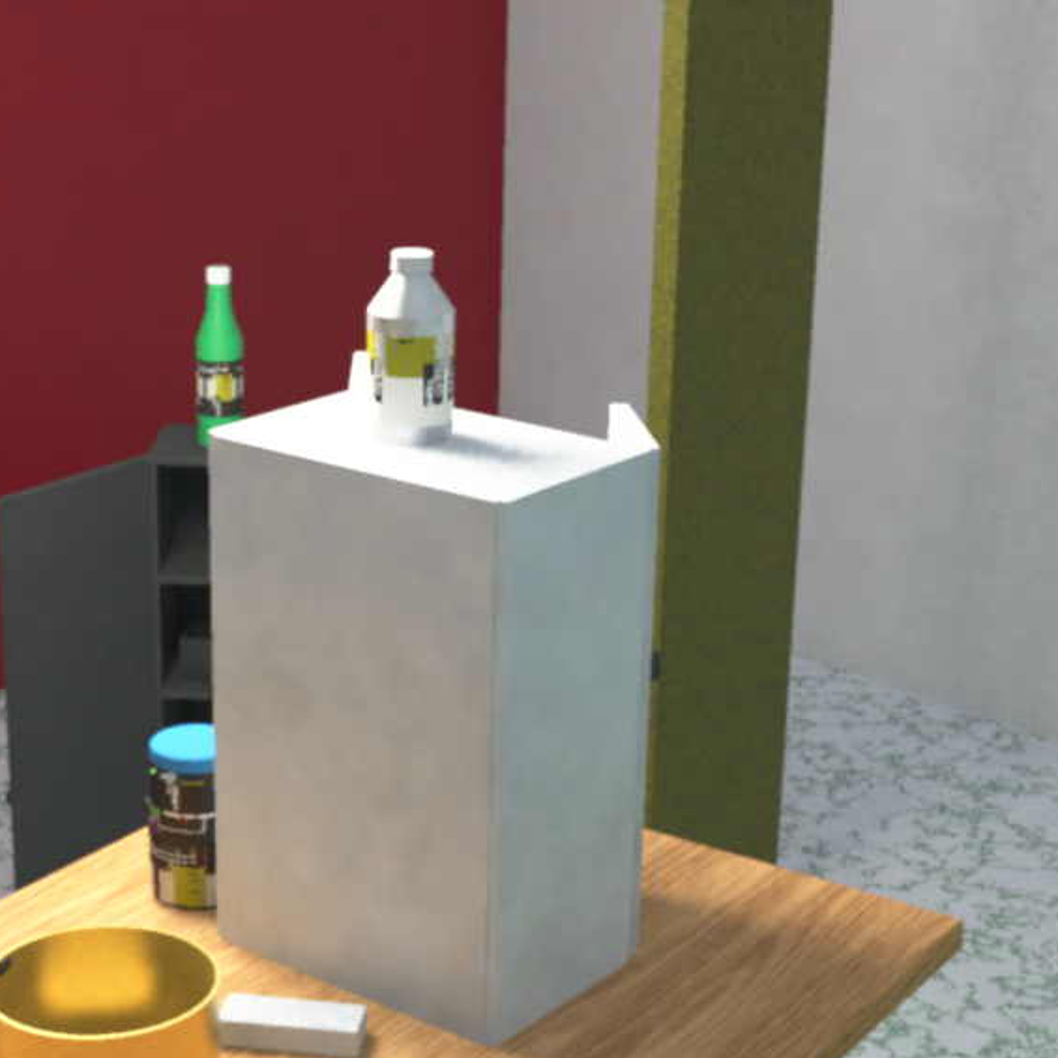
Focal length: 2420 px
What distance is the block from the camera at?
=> Approximately 1.81 m.
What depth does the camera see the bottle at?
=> Approximately 1.79 m.
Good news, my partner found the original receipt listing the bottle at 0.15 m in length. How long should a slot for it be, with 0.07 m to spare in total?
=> 0.22 m.
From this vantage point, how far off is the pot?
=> Approximately 1.86 m.
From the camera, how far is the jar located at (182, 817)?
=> Approximately 2.05 m.
